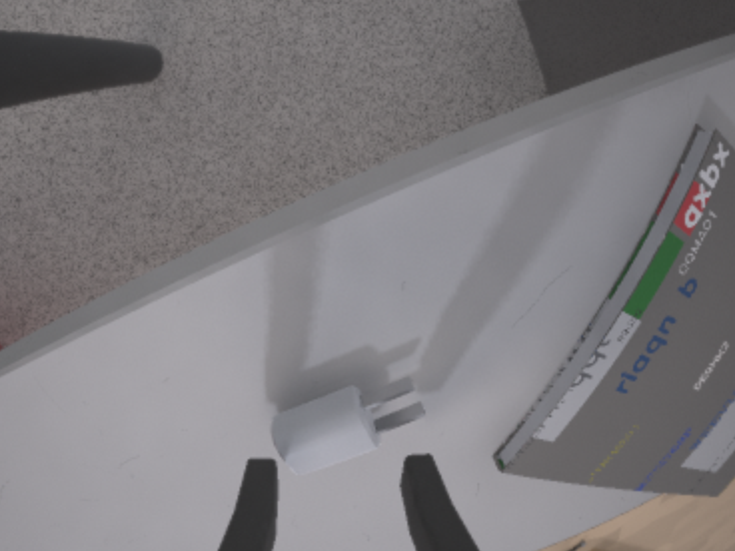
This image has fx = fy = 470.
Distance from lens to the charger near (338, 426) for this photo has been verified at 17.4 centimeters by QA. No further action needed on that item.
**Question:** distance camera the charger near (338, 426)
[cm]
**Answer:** 17.4 centimeters

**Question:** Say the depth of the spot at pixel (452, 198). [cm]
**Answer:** 16.4 centimeters

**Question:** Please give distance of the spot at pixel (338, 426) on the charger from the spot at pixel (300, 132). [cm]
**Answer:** 115.4 centimeters

